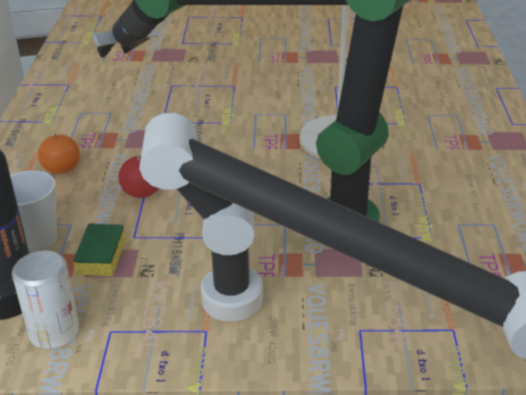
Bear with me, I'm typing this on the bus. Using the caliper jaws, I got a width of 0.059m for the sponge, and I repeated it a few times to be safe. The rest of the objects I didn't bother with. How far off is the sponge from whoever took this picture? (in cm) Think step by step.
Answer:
Real span ≈ 5.9 cm (given)
Endpoints: (80, 243), (119, 256)
Span in pixels = √((119 - 80)² + (256 - 243)²) = 41 px
Focal length ≈ 780 px
Distance from the camera = focal length · real span / span in pixels = 780 · 5.9 / 41 = 112.2 cm
